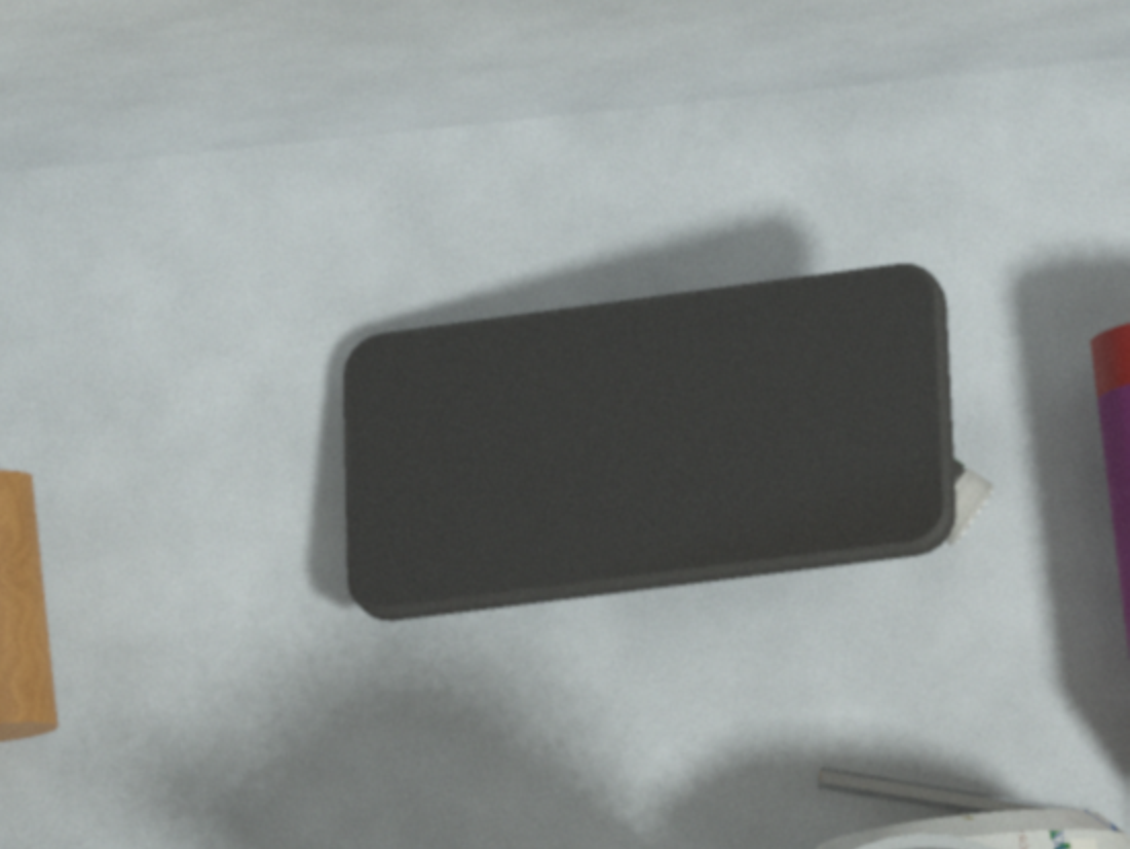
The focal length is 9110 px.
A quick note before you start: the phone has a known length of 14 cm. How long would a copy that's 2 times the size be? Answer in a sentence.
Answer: That comes to 28 cm.
